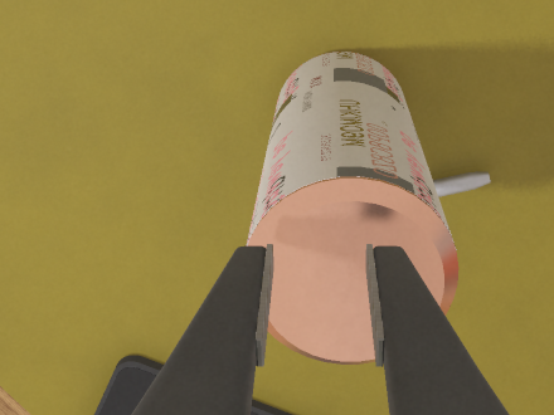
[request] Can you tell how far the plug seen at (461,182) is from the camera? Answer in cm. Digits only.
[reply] 29.6
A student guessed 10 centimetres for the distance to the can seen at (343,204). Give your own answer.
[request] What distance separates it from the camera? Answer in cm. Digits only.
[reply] 16.3
